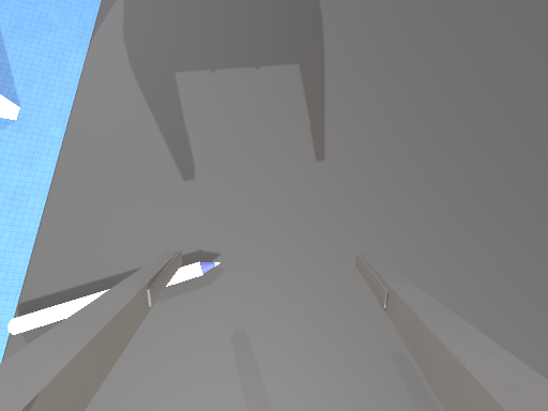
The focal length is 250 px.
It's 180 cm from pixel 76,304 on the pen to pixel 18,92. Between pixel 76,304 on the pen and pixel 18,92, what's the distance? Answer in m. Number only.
1.8
